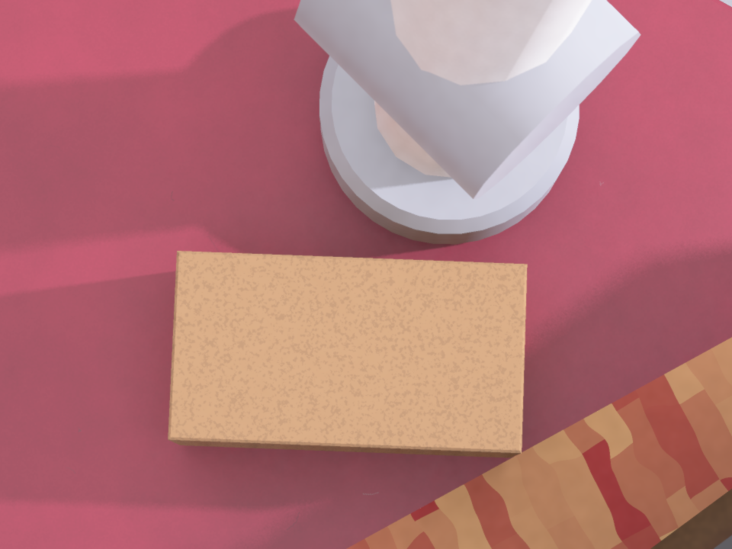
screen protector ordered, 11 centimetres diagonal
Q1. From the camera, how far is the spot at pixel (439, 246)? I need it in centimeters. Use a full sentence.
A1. The z-distance from the camera to the spot at pixel (439, 246) is 75.1 centimetres.

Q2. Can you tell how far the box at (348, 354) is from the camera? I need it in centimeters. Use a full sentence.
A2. The depth at the box at (348, 354) is 69.6 centimetres.

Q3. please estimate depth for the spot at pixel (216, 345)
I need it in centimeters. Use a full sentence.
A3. Relative to the camera, the spot at pixel (216, 345) sits at a depth of 69.6 centimetres.

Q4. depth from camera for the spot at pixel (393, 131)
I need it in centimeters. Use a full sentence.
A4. The depth of the spot at pixel (393, 131) is 68.6 centimetres.

